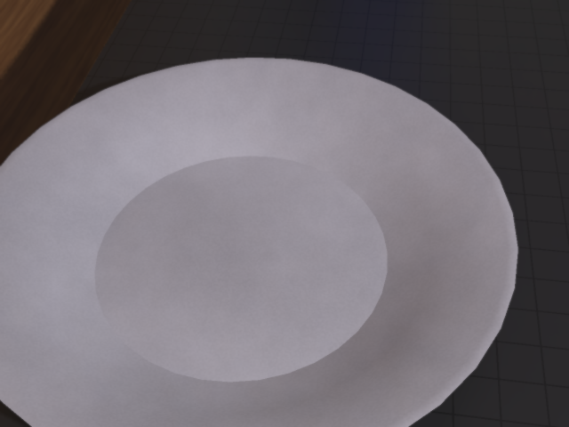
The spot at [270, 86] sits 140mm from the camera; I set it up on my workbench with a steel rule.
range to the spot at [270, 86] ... 140mm
